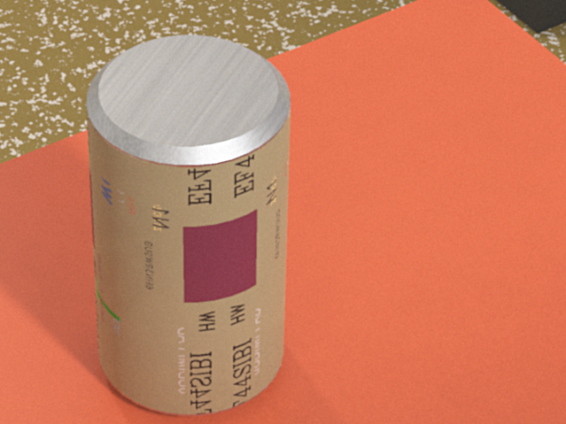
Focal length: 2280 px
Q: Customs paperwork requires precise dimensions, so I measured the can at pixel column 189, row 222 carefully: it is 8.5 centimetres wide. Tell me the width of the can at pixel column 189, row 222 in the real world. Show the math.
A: True span = 8.5 cm (as stated)
No estimate is needed, so the answer is 8.5 cm.
